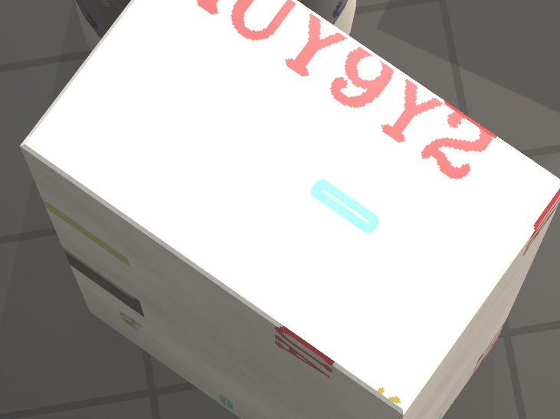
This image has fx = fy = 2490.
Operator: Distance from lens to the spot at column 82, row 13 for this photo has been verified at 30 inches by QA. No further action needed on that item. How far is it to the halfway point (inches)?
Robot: 15
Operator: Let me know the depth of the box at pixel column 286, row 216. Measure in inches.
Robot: 23
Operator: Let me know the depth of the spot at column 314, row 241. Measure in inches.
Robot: 23
